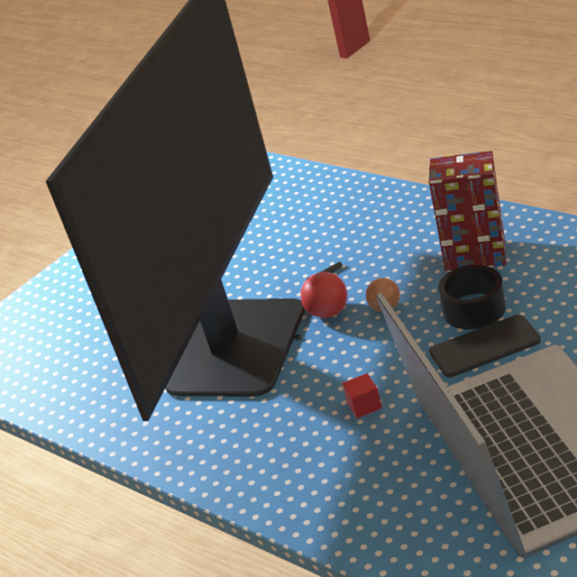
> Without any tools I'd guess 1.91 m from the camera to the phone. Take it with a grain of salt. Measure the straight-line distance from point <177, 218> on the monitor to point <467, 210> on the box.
Just about 0.45 m.
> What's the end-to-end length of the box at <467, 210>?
Looks like 0.17 m.
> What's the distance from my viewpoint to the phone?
Roughly 1.64 m from the viewpoint.
